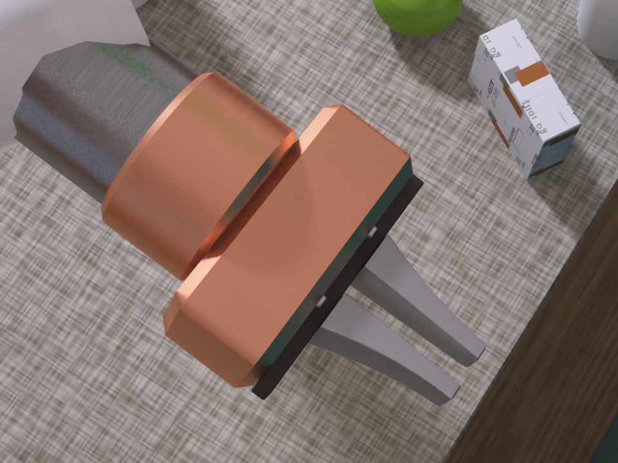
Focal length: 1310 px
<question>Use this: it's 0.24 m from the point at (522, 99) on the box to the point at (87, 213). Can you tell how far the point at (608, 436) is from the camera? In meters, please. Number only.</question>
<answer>1.177</answer>
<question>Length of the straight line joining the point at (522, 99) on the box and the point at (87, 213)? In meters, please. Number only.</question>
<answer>0.24</answer>
